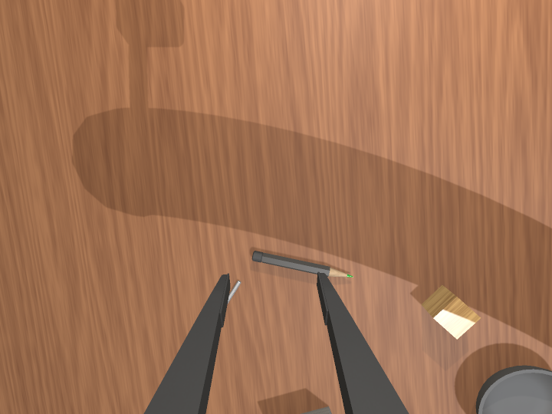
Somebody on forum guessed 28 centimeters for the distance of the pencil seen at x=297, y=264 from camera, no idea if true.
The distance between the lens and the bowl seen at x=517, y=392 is 26 centimeters.
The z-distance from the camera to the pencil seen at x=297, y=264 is 27 centimeters.
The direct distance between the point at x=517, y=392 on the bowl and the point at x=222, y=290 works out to 30 centimeters.
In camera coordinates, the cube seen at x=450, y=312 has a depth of 24 centimeters.
